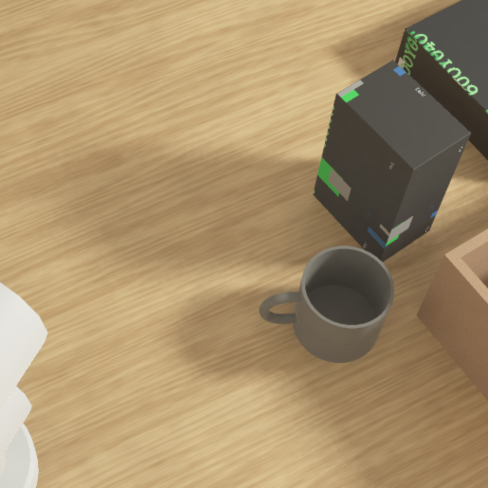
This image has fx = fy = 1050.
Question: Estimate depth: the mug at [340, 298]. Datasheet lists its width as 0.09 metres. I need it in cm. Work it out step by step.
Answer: True span ≈ 9.0 cm (your figure)
Edge pixels: (302, 275), (379, 331)
Span in pixels = √((379 − 302)² + (331 − 275)²) = 95 px
Depth = focal length × true span ÷ span in pixels = 1050 × 9.0 ÷ 95 = 99.5 cm
